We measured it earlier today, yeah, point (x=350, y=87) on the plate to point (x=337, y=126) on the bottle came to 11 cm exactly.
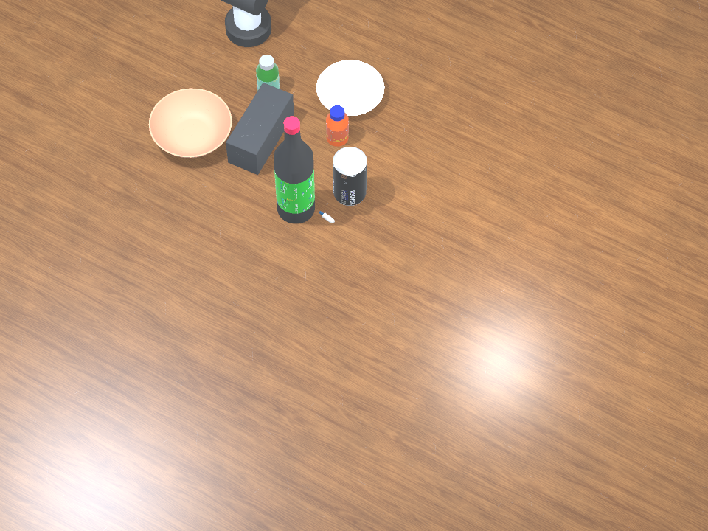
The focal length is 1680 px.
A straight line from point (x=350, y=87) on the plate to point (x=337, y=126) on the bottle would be 11 cm long.
